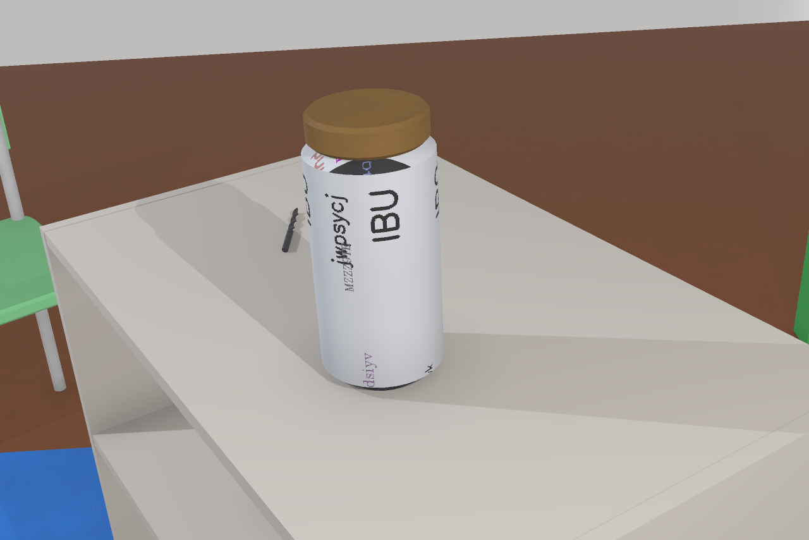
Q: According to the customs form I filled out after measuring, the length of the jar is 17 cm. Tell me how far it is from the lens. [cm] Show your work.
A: Actual span ≈ 17.0 cm (your figure)
Edges: (365, 88), (380, 390)
Apparent span = sqrt((380 - 365)^2 + (390 - 88)^2) = 302 px
Focal length ≈ 1030 px
Distance from the camera = focal length * actual span / apparent span = 1030 * 17.0 / 302 = 58.0 cm
